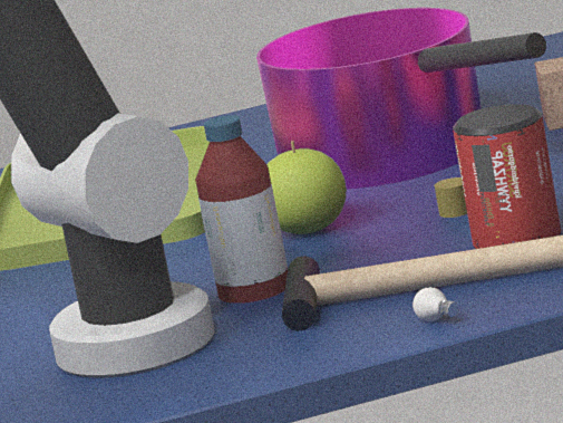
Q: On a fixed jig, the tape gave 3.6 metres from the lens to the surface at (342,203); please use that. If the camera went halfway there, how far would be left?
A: 1.8 metres
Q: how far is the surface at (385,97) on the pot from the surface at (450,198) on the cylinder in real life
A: 0.21 metres
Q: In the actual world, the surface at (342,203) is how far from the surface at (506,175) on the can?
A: 0.3 metres
